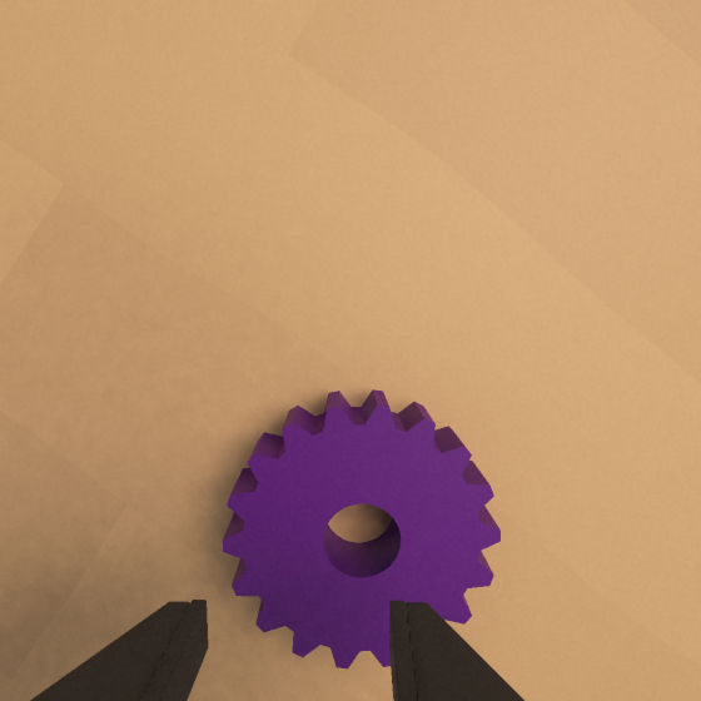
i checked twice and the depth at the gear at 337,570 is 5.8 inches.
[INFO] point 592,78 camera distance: 6 inches.
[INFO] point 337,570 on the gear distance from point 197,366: 2.5 inches.
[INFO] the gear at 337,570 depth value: 5.8 inches.
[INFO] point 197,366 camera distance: 6.3 inches.
